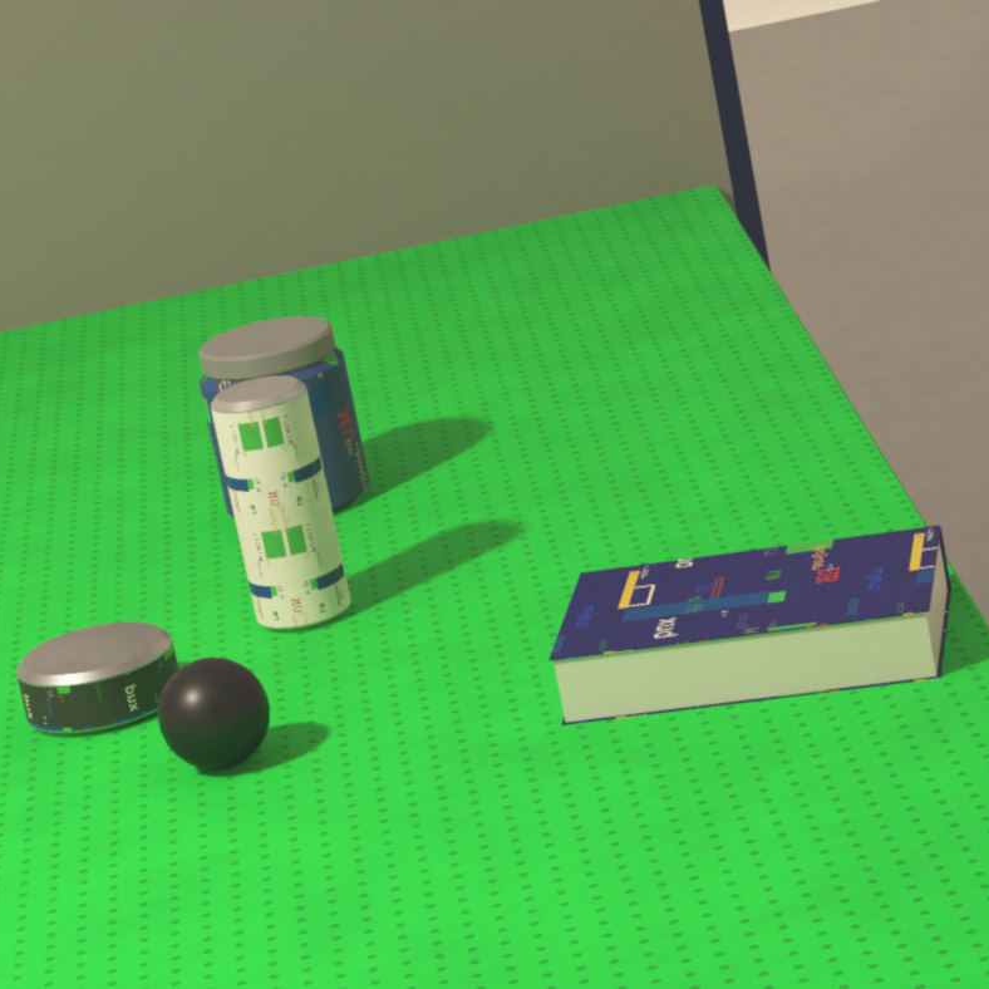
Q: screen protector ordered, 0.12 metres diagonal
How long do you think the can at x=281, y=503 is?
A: The span of the can at x=281, y=503 along its longest direction is 0.14 metres.
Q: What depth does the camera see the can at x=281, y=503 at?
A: The camera sees the can at x=281, y=503 at a depth of 2.32 metres.
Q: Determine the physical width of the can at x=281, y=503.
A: The span of the can at x=281, y=503 from edge to edge is 0.05 metres.
